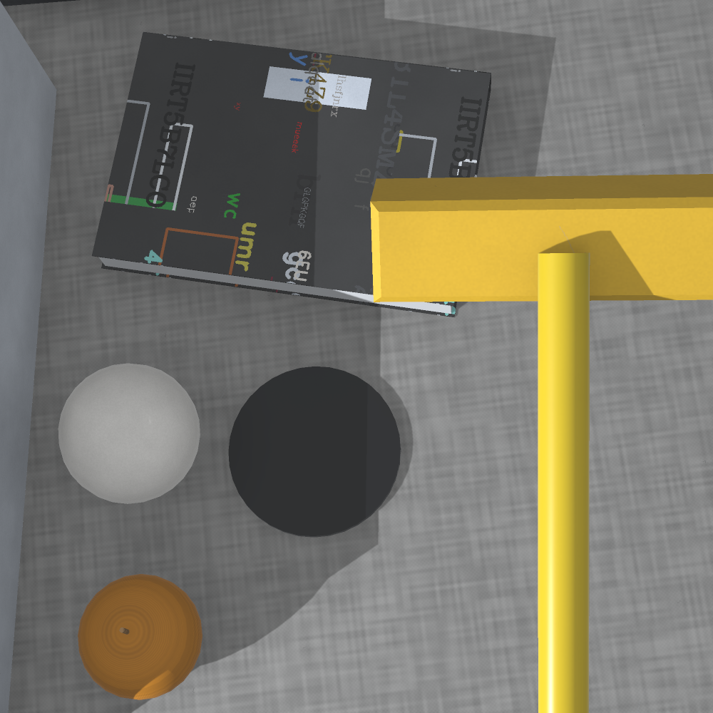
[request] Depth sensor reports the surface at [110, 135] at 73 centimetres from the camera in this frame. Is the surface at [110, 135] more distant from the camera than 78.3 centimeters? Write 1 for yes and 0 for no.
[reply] 0
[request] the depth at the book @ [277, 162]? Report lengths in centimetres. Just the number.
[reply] 69.8
